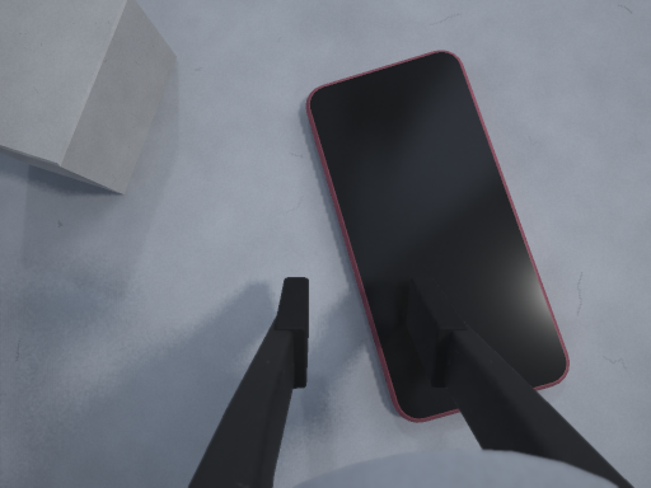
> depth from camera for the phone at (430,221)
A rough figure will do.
0.16 m
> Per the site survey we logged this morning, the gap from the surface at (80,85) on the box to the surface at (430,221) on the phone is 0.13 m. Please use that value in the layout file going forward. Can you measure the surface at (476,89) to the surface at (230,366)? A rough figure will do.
0.15 m
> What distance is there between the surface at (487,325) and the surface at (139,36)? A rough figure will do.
0.17 m
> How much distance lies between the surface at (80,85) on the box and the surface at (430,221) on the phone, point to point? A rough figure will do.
0.13 m
